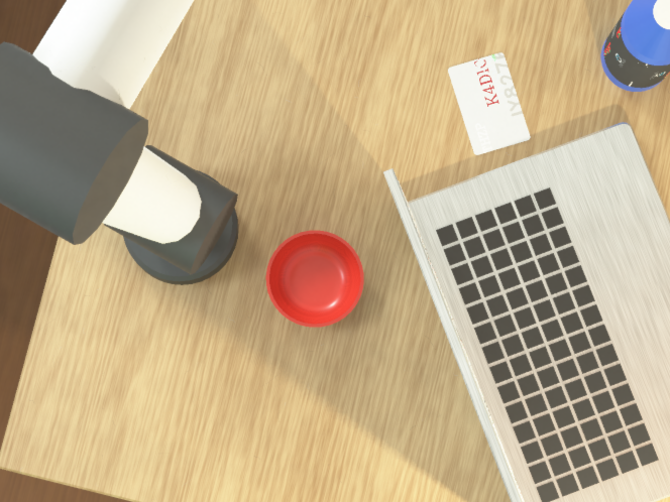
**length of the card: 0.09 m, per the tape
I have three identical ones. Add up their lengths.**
Going by the figure you gave, it's 0.27 m.

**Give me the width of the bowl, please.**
0.09 m wide.

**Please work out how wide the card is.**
0.06 m

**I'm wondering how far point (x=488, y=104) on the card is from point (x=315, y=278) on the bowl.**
I get 0.24 m.

